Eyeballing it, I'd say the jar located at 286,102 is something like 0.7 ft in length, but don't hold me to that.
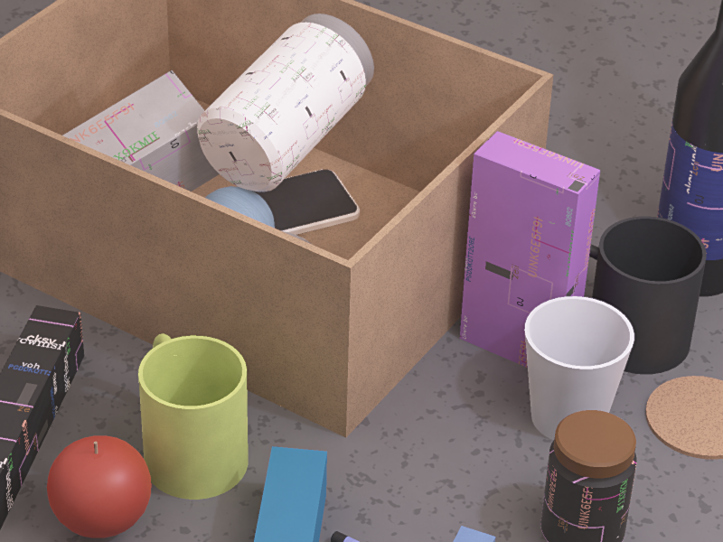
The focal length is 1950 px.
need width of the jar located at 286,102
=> About 0.3 ft.
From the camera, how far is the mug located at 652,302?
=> Somewhere near 5 ft.
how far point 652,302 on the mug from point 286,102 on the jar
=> Close to 1.1 ft.
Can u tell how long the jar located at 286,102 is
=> It measures roughly 0.5 ft.
